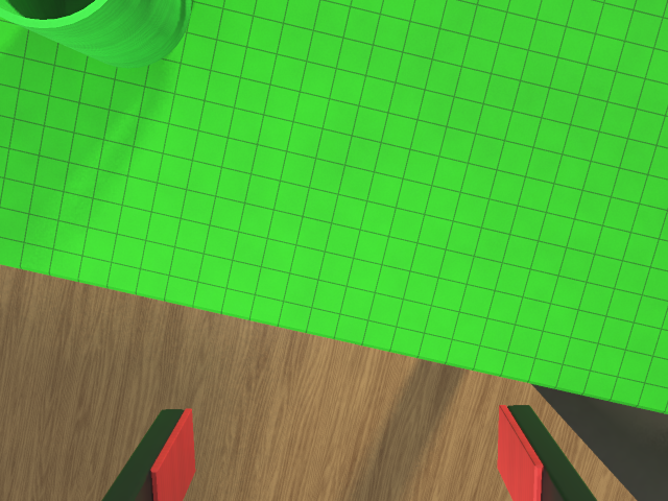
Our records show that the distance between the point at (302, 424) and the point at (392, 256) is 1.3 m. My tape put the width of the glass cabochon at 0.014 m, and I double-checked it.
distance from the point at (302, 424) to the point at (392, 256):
1.3 m
